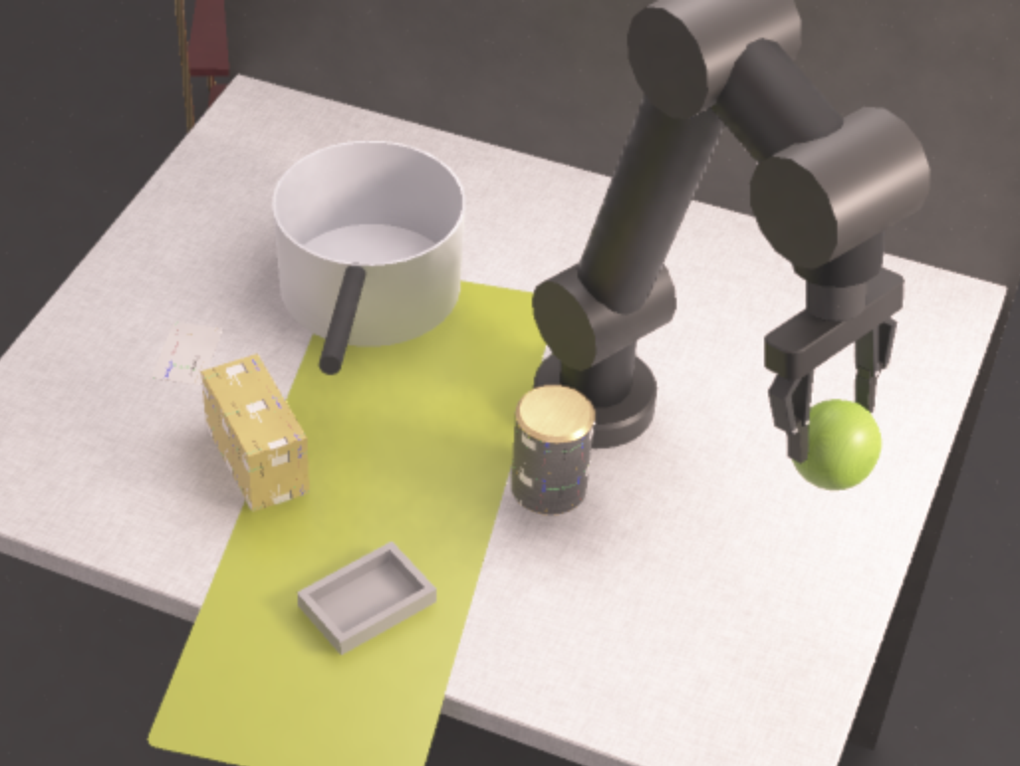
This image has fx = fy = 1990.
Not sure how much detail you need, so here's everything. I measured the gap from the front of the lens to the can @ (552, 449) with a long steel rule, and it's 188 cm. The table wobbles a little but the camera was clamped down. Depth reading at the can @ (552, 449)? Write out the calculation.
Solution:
Distance from the camera = 188.0 cm (your figure)
Answer: 188.0 cm
